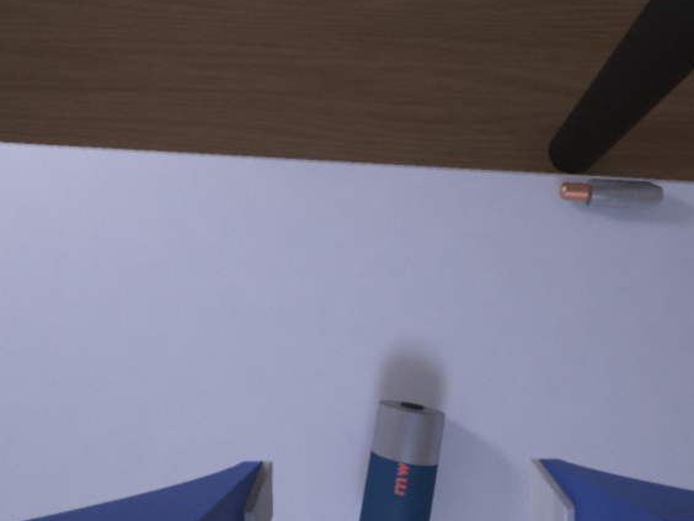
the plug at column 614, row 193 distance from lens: 29 centimetres
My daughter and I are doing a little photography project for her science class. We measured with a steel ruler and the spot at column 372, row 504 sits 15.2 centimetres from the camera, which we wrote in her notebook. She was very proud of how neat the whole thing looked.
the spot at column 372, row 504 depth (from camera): 15.2 centimetres
